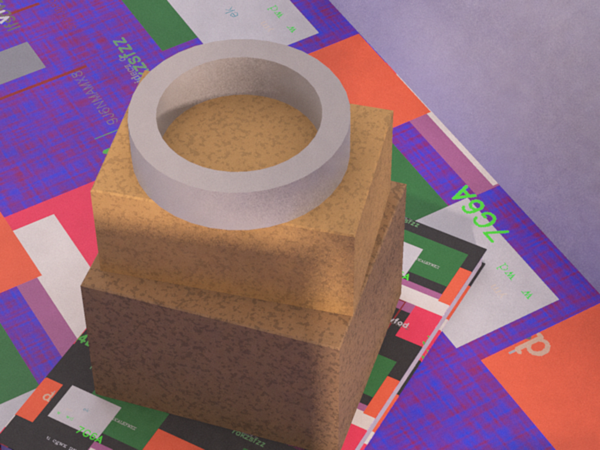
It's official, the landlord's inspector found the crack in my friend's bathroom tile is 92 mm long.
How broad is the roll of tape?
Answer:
100 mm
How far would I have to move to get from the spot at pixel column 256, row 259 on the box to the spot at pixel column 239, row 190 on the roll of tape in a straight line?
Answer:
52 mm
